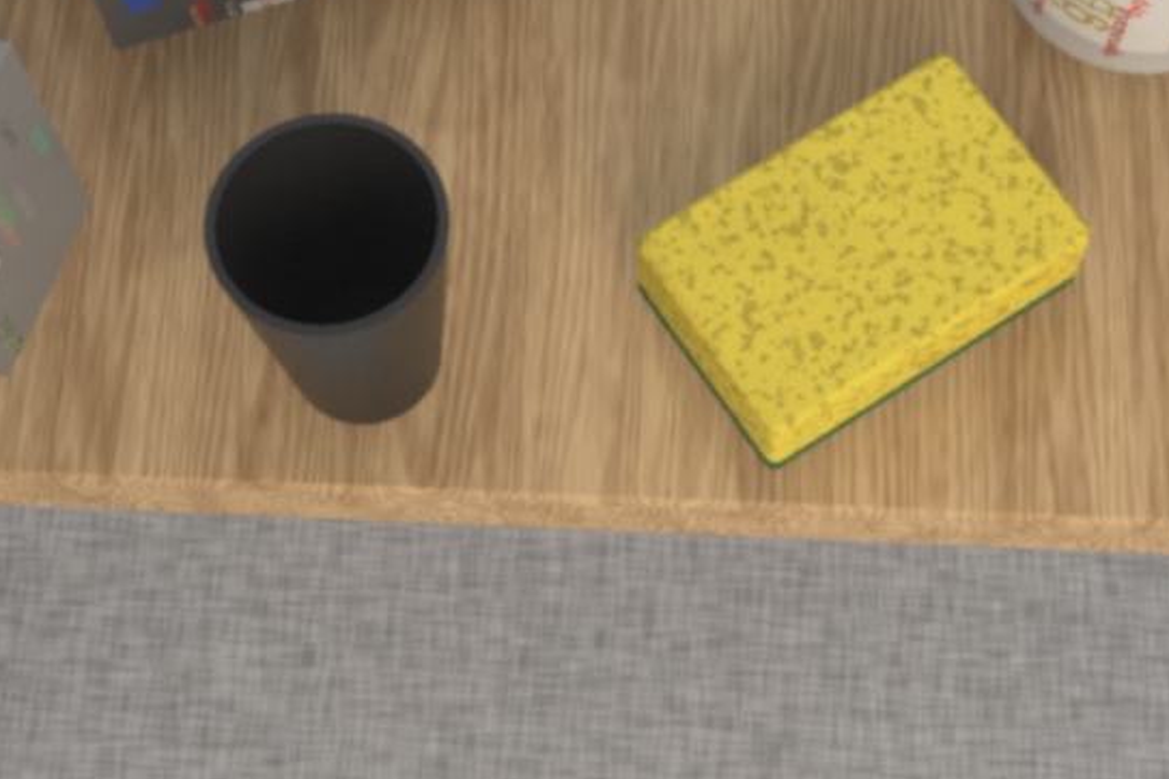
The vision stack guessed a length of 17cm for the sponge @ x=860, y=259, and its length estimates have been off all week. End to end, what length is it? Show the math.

Distance ≈ 70.1 cm
Opposite edges: (692, 362), (1025, 151)
Size in pixels = sqrt((1025 - 692)^2 + (362 - 151)^2) = 394 px
Focal length ≈ 2360 px
True size = distance * size in pixels / focal length = 70.1 * 394 / 2360 = 11.7 cm
